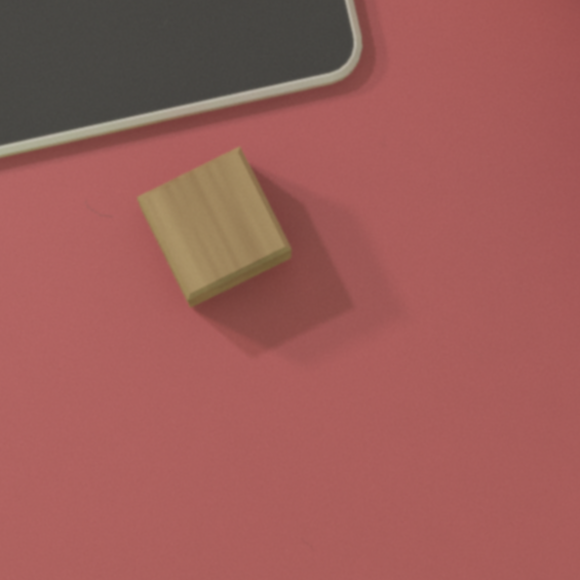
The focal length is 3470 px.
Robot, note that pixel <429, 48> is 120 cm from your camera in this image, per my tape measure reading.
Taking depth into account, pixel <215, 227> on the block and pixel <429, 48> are 10.6 cm apart.
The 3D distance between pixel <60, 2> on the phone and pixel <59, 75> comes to 2.5 cm.
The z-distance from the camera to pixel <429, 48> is 120 cm.
